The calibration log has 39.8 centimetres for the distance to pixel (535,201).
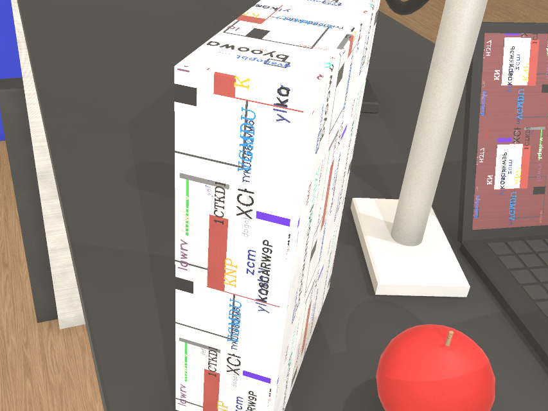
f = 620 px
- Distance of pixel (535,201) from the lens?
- 39.8 centimetres
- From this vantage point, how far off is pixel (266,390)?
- 23.9 centimetres
